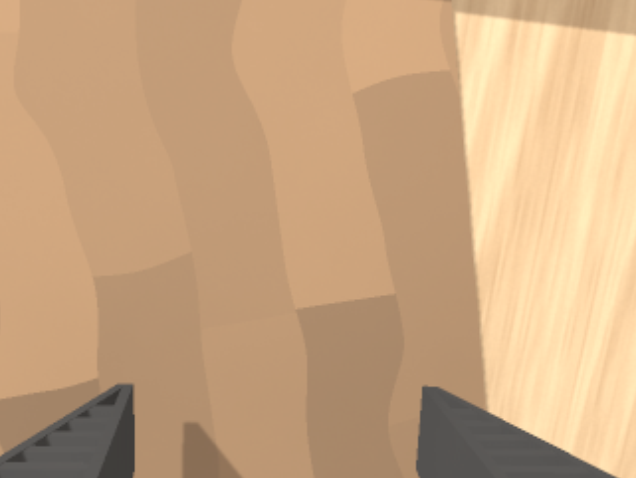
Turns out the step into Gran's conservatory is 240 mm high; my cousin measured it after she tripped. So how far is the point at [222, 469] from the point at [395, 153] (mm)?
75
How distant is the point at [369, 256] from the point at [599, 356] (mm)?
55
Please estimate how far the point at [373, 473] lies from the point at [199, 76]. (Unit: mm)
91
